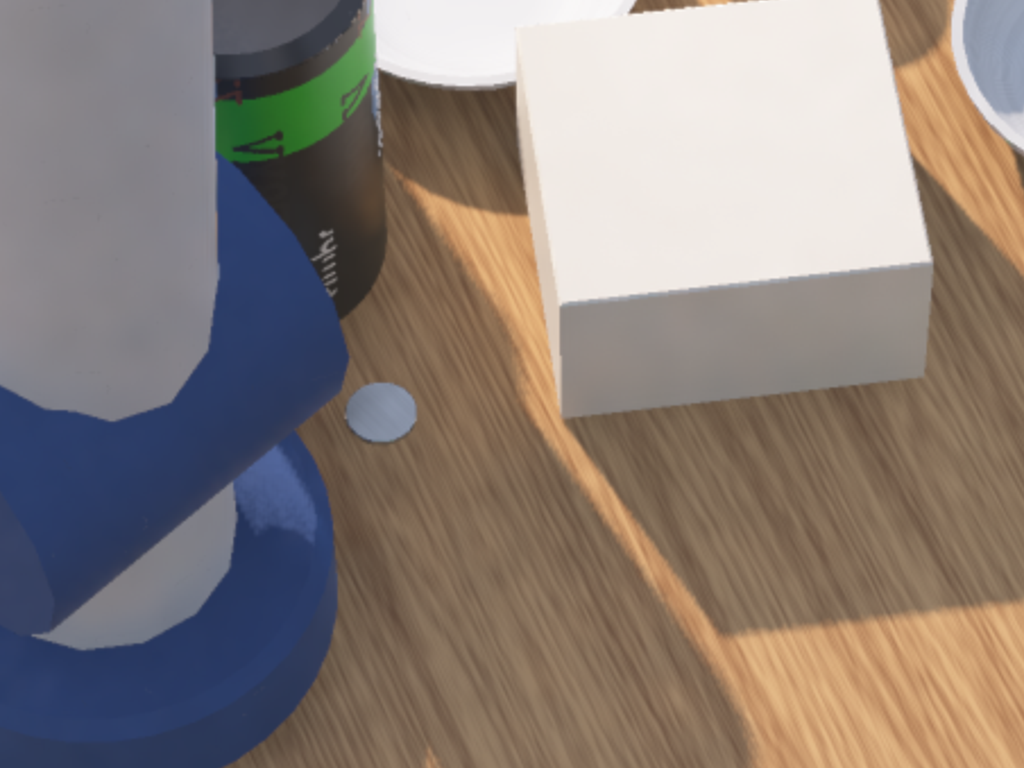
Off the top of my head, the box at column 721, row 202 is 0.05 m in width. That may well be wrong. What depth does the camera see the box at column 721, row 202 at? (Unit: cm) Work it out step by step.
Physical size: about 9.6 cm
Edges: (531, 223), (914, 179)
Size in the image = sqrt((914 - 531)^2 + (223 - 179)^2) = 386 px
Focal length: about 5530 px
Depth = focal length * physical size / size in the image = 5530 * 9.6 / 386 = 137.5 cm
